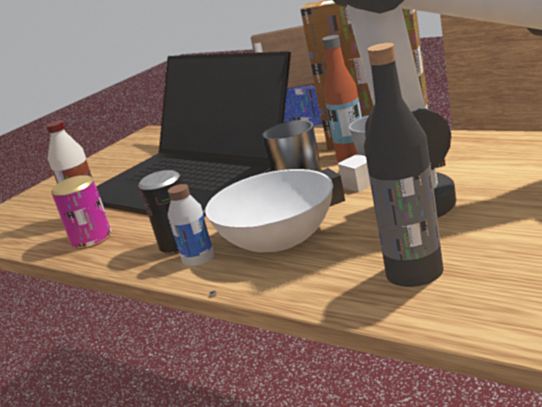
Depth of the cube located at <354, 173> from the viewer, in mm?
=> ~1185 millimetres.
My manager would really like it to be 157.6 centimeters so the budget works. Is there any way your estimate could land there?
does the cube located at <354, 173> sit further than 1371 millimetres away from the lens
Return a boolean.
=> False
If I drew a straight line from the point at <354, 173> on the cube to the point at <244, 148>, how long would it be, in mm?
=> ~317 millimetres.
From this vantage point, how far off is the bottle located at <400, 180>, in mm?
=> ~835 millimetres.
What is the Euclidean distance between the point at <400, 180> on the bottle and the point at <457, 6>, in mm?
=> ~274 millimetres.
